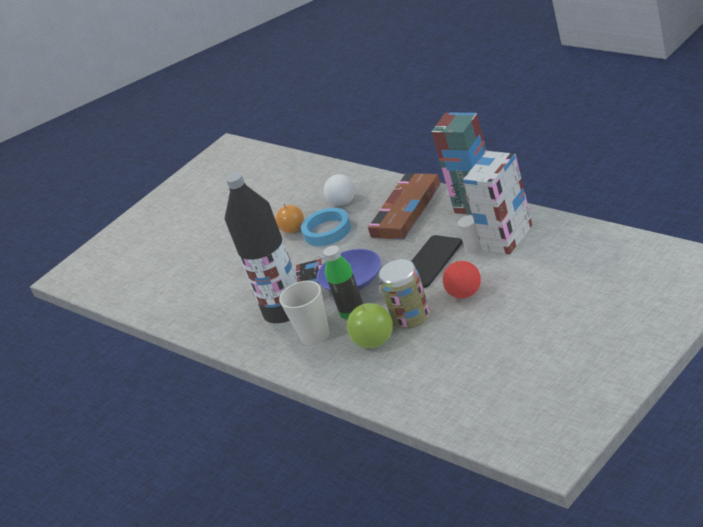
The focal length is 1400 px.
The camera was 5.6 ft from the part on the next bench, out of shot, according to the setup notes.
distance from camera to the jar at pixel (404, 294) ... 8.2 ft
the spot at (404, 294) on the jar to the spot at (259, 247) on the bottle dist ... 0.9 ft
